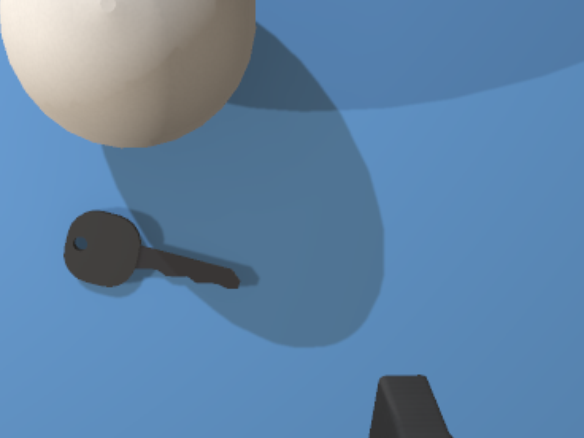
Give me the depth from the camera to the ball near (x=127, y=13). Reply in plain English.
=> 14 cm from the camera.
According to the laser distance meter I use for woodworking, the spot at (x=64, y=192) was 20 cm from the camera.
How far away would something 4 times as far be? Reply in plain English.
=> That comes to 80 cm.
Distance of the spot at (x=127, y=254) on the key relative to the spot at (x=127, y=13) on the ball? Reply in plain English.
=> 7.9 cm
